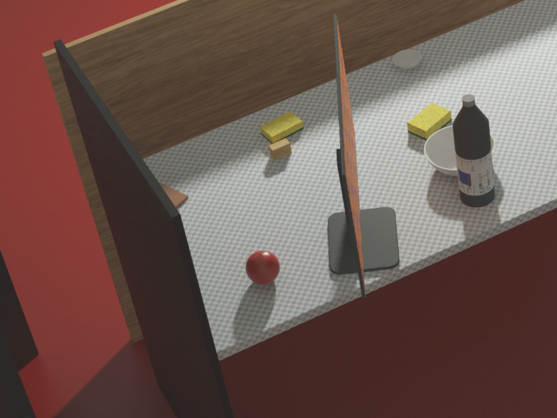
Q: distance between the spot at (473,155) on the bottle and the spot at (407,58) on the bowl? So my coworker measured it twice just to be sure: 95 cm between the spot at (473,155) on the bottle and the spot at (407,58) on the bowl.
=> 95 cm
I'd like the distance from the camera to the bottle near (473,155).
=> 521 cm
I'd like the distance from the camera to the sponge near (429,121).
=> 569 cm
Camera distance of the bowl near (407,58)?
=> 606 cm
